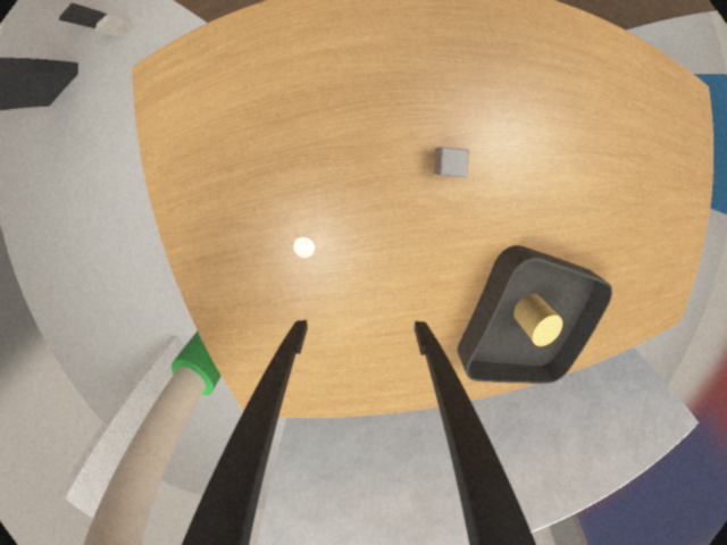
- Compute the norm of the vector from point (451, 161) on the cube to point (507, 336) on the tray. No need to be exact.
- 11 inches
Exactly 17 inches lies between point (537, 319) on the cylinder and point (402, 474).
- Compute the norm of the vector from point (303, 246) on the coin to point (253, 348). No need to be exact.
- 7 inches
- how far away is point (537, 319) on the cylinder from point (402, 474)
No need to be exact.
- 17 inches
